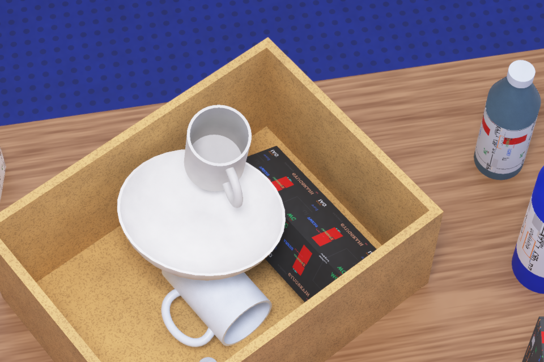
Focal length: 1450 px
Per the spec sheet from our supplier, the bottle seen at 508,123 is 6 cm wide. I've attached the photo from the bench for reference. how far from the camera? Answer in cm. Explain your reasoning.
Real span = 6.0 cm (as stated)
Opposite edges: (483, 113), (533, 126)
Span in pixels = √((533 − 483)² + (126 − 113)²) = 52 px
Distance from the camera = focal length × real span / span in pixels = 1450 × 6.0 / 52 = 167.3 cm
